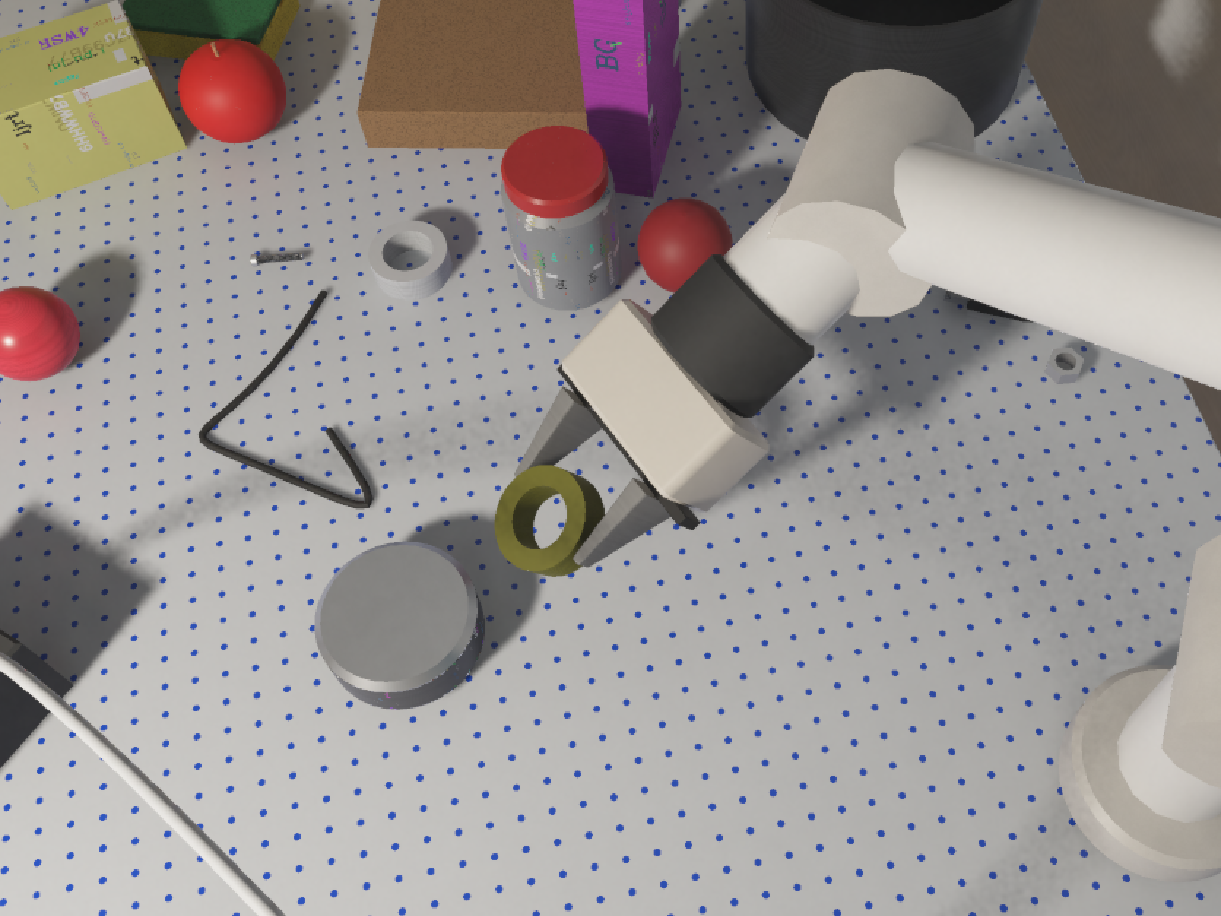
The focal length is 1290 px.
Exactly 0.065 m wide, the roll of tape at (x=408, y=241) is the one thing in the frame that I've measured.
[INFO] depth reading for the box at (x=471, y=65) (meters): 1.162
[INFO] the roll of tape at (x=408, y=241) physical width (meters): 0.065
